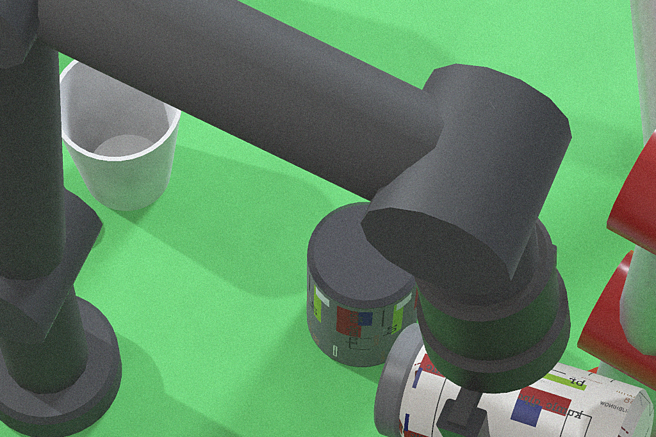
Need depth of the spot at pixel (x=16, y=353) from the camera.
1405 mm.
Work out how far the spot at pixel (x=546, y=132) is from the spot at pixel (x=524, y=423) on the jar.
240 mm.
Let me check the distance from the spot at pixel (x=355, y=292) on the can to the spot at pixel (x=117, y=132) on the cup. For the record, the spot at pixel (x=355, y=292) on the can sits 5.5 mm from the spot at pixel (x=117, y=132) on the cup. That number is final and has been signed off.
About 251 mm, going by the photo. Is 5.5 mm a typo?
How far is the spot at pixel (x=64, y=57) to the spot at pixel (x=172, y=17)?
643 mm.
